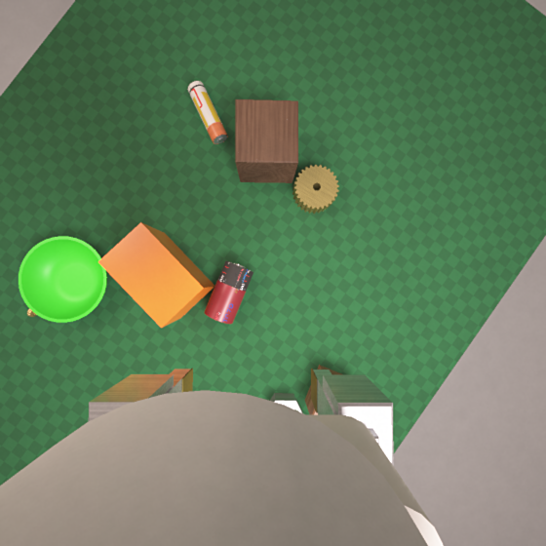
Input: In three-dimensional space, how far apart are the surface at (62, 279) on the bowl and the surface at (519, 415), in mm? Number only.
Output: 1699
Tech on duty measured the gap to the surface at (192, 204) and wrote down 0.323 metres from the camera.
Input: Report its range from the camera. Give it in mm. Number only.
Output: 323
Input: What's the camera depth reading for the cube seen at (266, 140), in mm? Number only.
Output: 266
